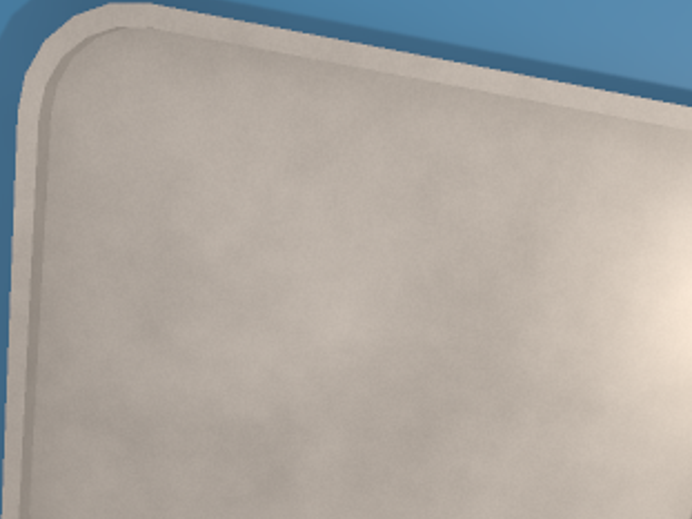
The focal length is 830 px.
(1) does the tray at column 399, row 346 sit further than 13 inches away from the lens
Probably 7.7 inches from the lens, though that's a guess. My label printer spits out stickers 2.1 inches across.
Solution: No.
